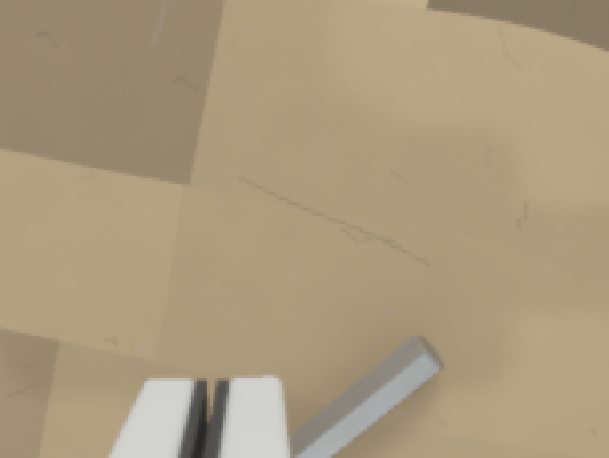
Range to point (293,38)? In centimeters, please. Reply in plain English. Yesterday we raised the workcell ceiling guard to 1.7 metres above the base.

The camera sees point (293,38) at a depth of 16.4 centimeters.

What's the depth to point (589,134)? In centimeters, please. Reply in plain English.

The depth of point (589,134) is 16.9 centimeters.

